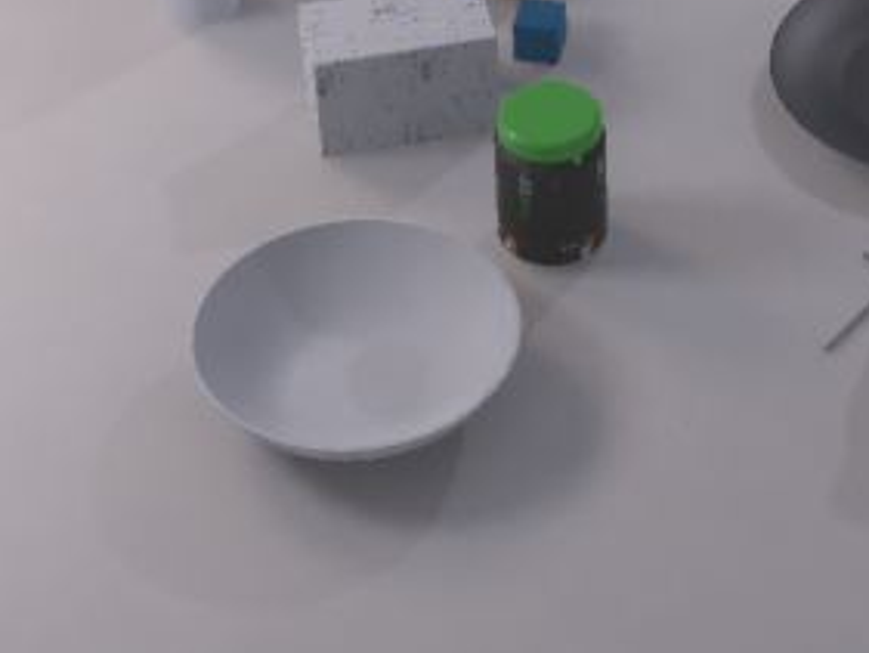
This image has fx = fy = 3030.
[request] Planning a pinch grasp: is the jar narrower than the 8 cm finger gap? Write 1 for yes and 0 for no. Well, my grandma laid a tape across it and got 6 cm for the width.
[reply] 1
